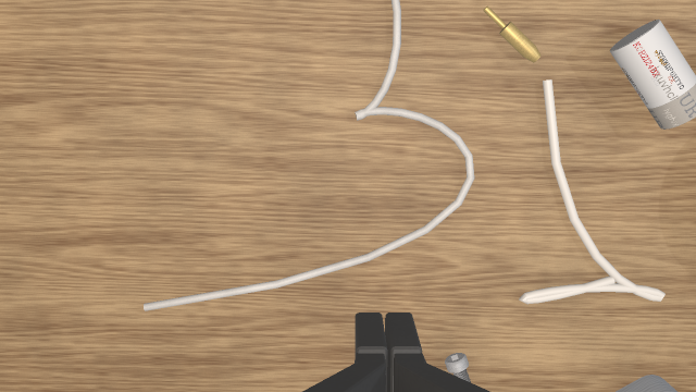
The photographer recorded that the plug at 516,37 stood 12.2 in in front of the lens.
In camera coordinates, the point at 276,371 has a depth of 13.6 in.
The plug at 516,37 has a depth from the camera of 12.2 in.
